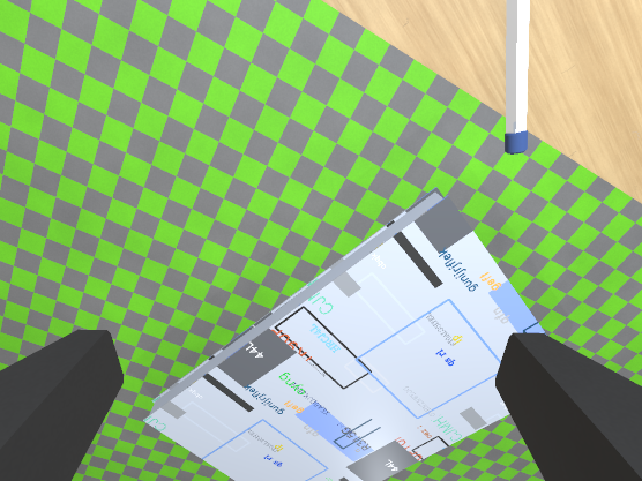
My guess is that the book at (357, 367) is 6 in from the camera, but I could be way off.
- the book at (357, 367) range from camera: 8 in
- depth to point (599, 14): 6 in
